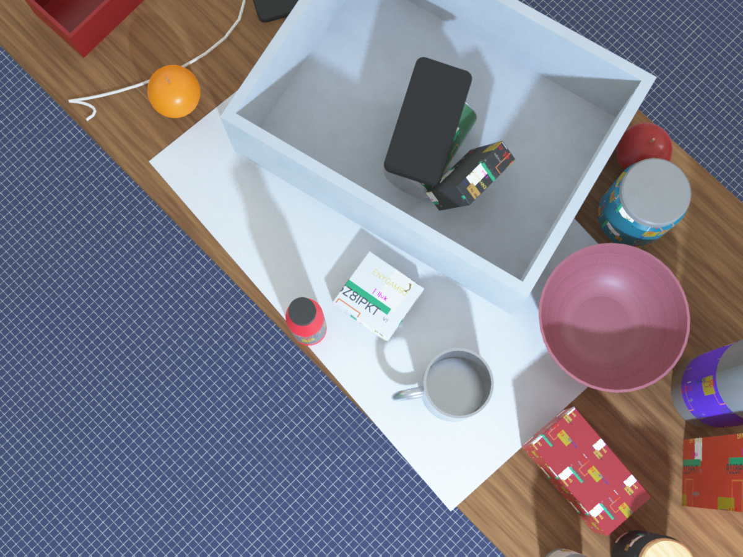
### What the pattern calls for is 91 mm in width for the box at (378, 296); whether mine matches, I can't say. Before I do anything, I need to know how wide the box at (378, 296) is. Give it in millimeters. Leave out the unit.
81

